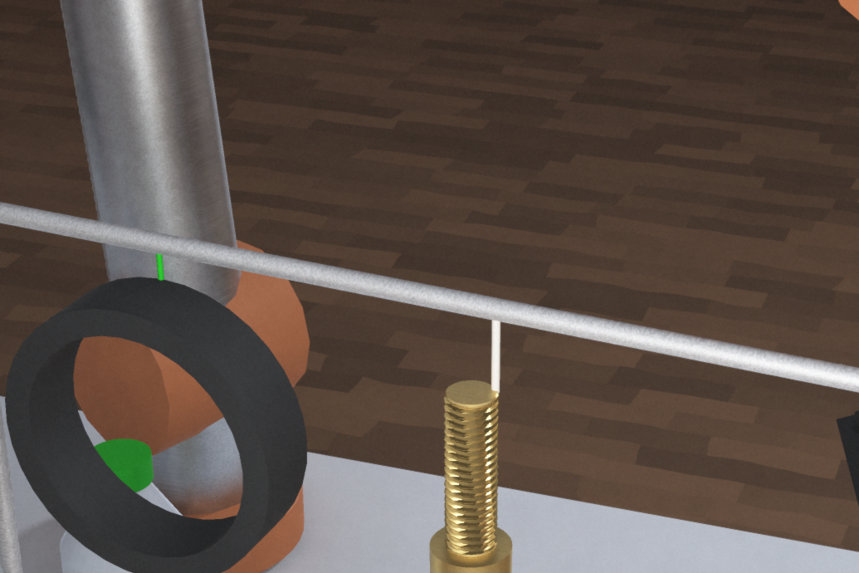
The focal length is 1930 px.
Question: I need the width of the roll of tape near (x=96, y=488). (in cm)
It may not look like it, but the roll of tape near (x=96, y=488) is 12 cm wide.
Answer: 12 cm

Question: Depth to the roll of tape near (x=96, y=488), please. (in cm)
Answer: roughly 81.8 cm

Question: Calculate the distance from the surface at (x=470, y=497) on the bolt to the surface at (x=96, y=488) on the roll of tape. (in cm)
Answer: roughly 17.7 cm

